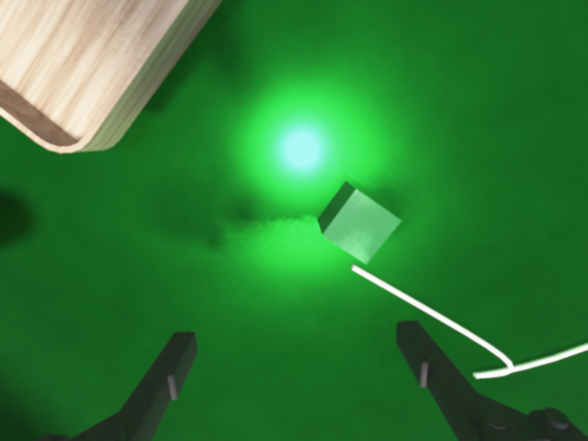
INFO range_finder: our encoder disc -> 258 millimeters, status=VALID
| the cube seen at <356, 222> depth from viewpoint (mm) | 155 |
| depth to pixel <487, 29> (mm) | 157 |
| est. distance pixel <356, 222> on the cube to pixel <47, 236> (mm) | 198 |
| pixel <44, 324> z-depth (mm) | 207 |
